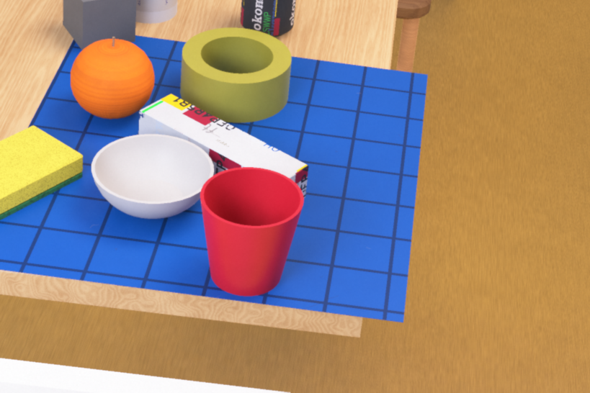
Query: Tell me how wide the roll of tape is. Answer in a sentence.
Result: Edge to edge, the roll of tape spans 0.11 meters.
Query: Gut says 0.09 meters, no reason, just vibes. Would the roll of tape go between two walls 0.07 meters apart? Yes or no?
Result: no
